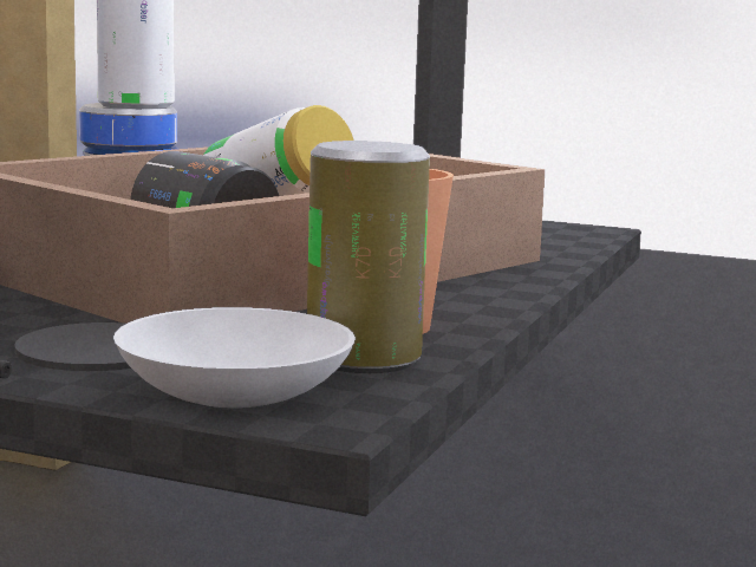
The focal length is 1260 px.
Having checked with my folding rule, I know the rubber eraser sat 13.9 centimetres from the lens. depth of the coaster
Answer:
~71.2 centimetres
